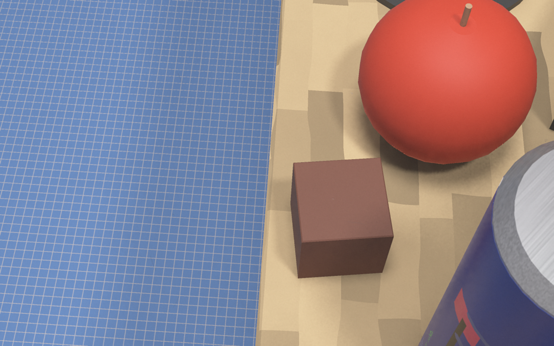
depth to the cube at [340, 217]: 30.6 centimetres
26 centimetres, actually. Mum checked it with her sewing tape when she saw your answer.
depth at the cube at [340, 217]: 26 centimetres
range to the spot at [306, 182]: 26.6 centimetres
